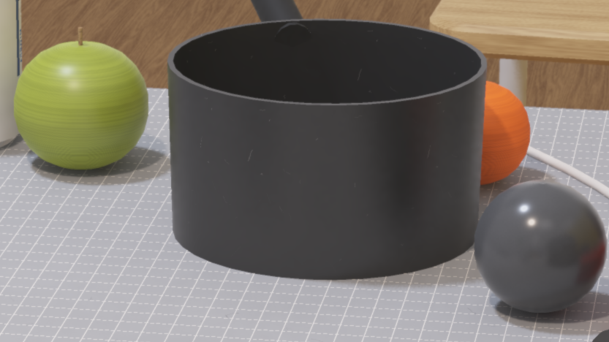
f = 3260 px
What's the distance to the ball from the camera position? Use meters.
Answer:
approximately 1.6 metres
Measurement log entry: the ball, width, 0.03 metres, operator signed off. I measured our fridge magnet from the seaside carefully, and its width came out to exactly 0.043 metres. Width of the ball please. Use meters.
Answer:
0.03 metres
